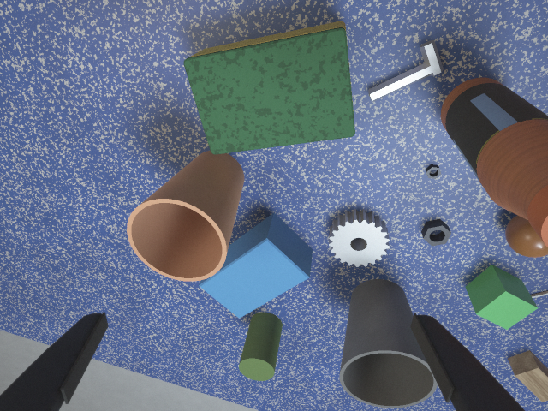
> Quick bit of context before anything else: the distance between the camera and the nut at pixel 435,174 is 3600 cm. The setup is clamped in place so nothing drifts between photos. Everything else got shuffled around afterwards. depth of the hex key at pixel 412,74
Around 24.6 cm.
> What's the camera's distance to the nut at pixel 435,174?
About 28.7 cm, going by the photo. Is 3600 cm a typo?
